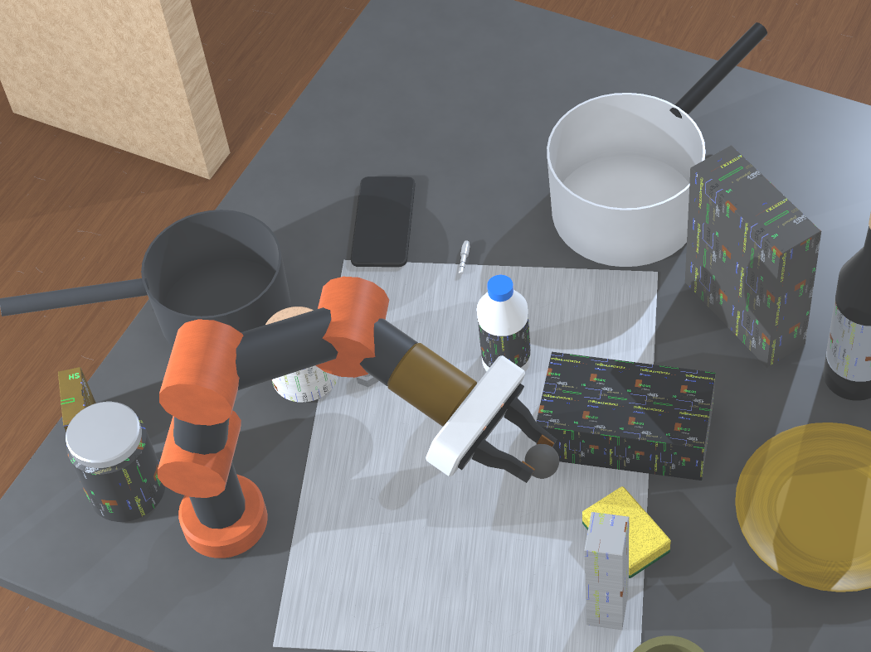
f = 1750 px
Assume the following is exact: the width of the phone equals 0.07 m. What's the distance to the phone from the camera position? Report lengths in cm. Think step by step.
Actual size = 7.0 cm (as stated)
Edges: (356, 218), (410, 224)
Apparent size = sqrt((410 - 356)^2 + (224 - 218)^2) = 54 px
Depth = focal length * actual size / apparent size = 1750 * 7.0 / 54 = 226.9 cm
